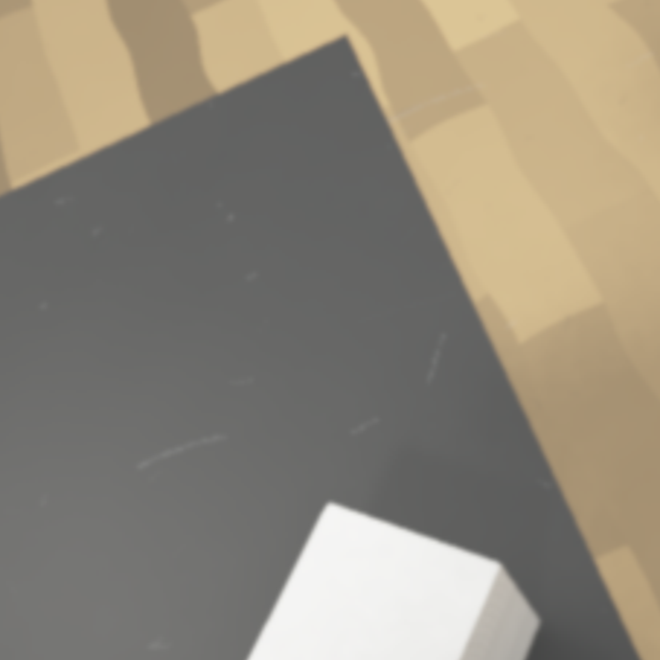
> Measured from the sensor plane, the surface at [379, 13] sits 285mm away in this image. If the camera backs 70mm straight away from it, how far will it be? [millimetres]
355
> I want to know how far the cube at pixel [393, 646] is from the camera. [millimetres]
162
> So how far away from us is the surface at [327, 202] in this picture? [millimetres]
257
